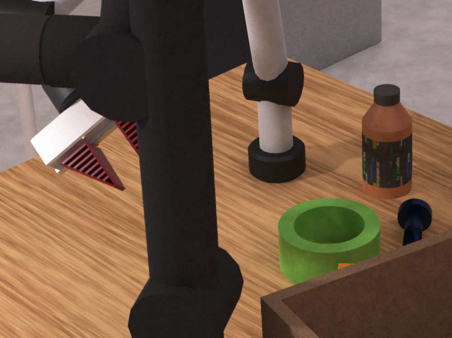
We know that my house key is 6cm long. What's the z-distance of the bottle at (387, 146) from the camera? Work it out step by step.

Physical size ≈ 13.5 cm
Edge pixels: (387, 84), (387, 199)
Size in the image = 199 - 84 = 115 px
Focal length ≈ 1500 px
Depth = focal length · physical size / size in the image = 1500 · 13.5 / 115 = 176.1 cm
